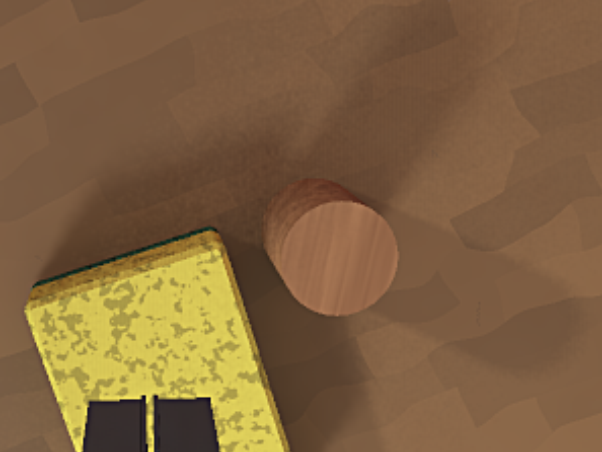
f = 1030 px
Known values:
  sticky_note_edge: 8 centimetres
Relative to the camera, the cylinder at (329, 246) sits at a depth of 30.7 centimetres.
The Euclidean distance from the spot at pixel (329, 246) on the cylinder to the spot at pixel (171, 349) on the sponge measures 6.1 centimetres.
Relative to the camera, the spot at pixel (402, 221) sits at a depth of 35.6 centimetres.
